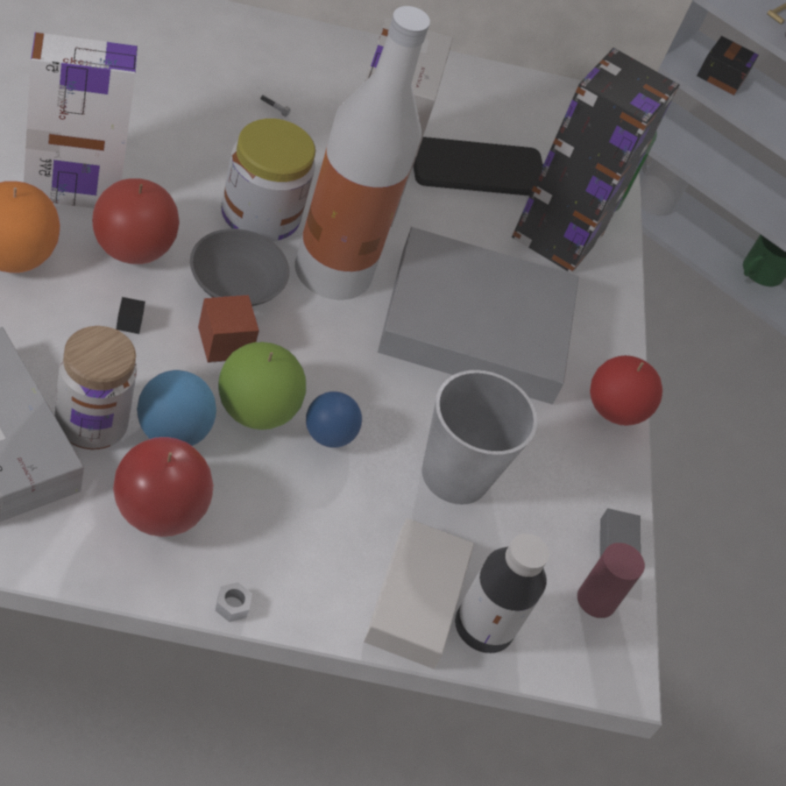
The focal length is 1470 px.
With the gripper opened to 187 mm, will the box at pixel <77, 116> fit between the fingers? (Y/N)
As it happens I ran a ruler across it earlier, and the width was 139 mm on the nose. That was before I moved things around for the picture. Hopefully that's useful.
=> Y
